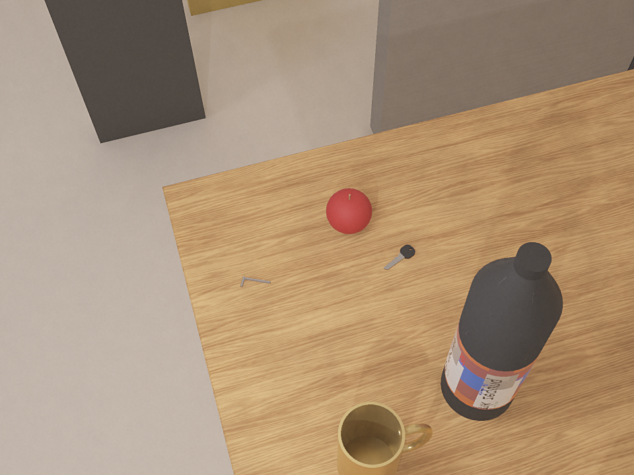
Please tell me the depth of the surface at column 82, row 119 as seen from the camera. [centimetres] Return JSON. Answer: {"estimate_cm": 240}
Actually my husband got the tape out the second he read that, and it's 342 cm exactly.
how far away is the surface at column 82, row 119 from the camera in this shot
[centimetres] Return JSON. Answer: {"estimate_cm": 342}
